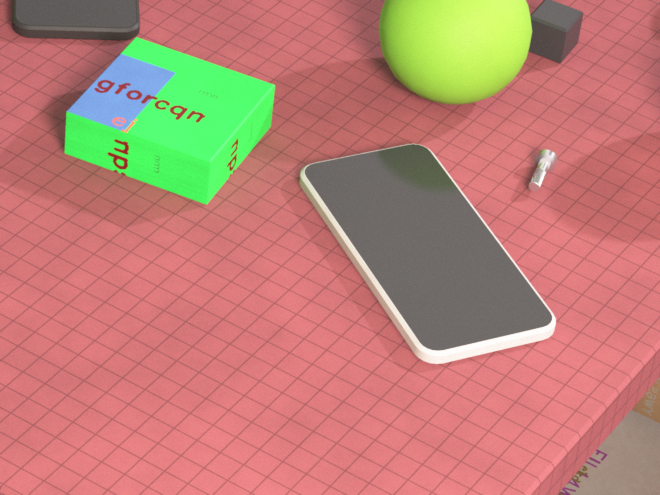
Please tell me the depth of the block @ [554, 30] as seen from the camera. I'd say 4.9ft.
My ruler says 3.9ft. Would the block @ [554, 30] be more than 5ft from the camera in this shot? Nope
